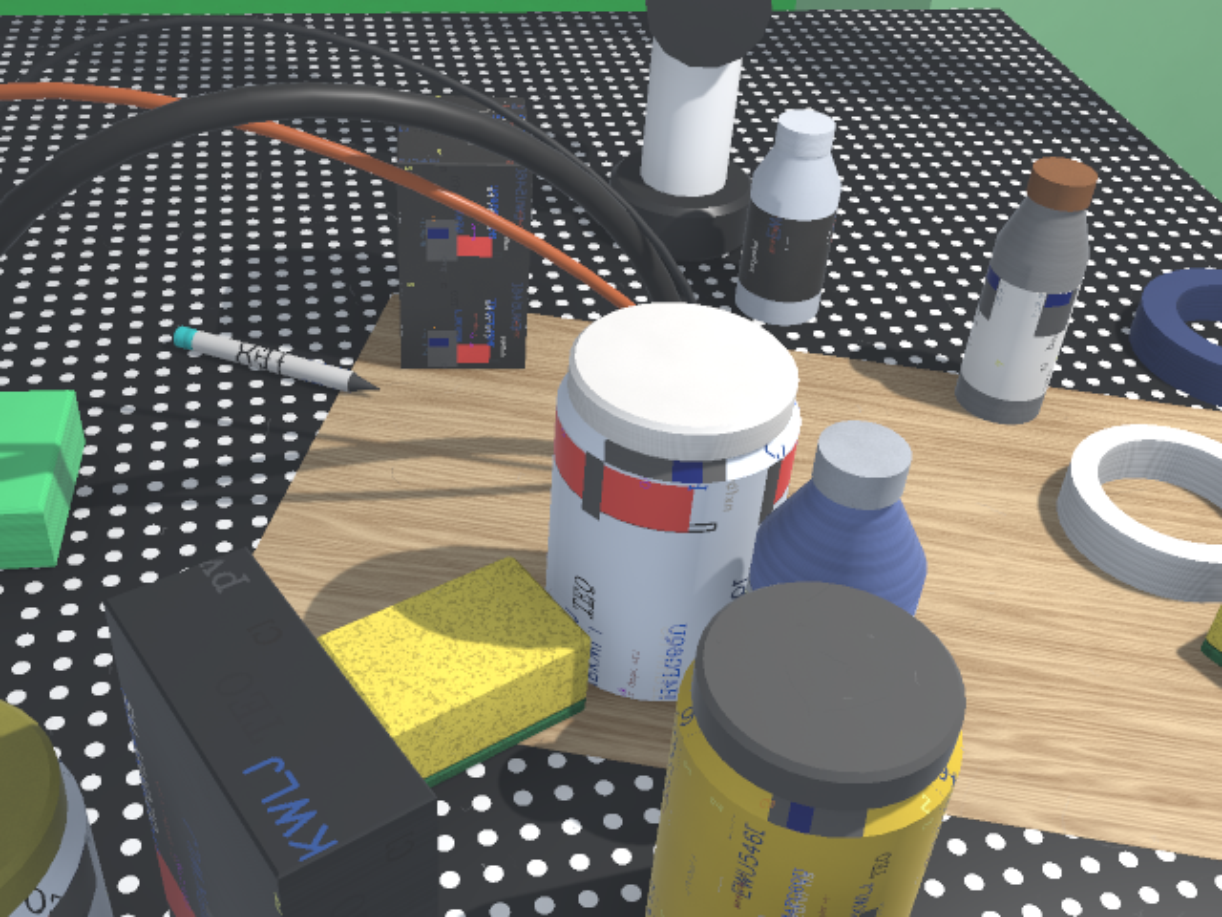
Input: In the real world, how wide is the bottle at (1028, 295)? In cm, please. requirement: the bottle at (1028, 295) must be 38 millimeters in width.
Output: 4.3 centimeters
